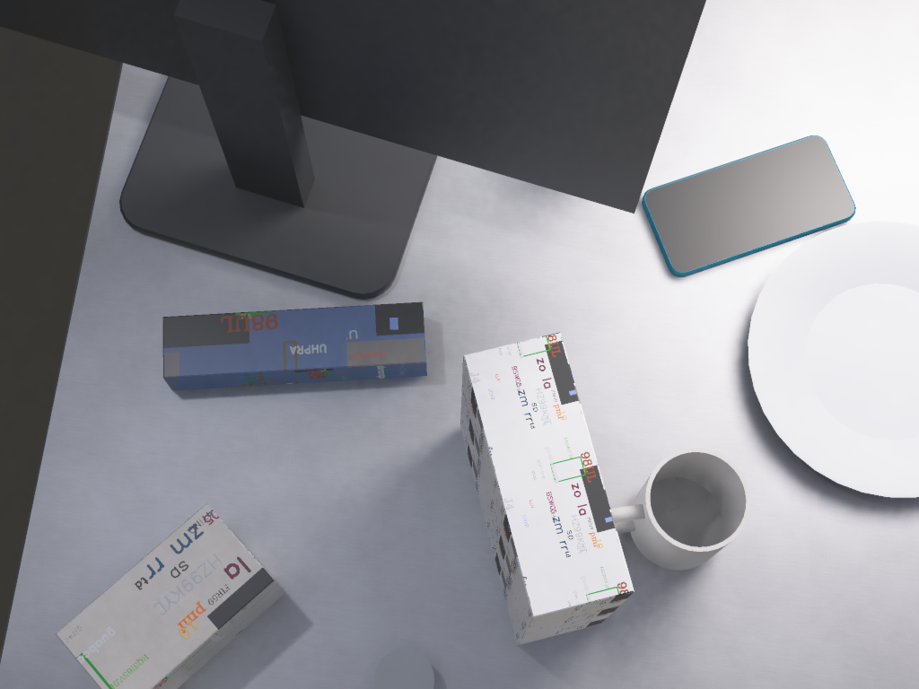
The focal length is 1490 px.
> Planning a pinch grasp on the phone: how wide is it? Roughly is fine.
My estimate is 7 cm.
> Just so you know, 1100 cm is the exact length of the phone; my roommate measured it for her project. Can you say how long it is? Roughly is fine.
About 15 cm, going by the photo. Is 1100 cm a typo?
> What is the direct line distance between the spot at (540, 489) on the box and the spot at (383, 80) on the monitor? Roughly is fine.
It comes to 27 cm.
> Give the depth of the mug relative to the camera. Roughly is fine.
Estimated at 108 cm.
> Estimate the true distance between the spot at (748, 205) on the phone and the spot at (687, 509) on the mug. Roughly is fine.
roughly 24 cm
